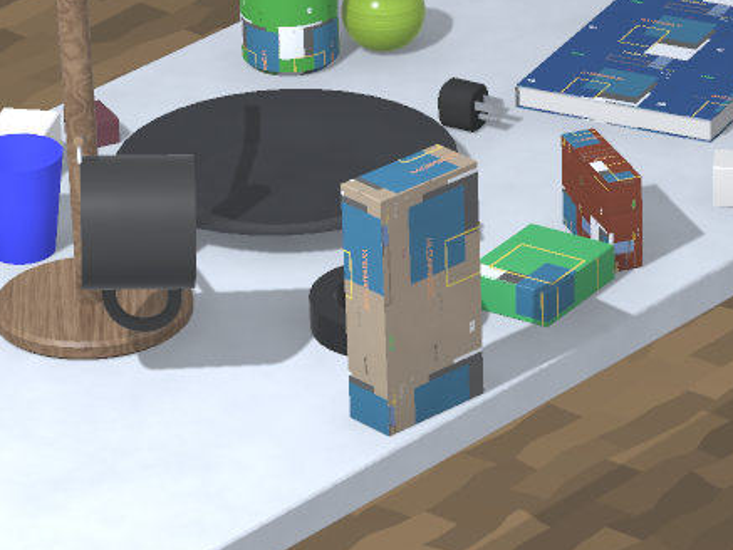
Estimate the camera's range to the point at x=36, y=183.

approx. 3.59 m

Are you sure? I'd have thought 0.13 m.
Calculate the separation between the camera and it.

approx. 3.59 m

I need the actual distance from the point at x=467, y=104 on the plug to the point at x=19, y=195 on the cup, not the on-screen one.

approx. 0.38 m

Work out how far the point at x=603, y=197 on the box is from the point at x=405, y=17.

approx. 0.39 m

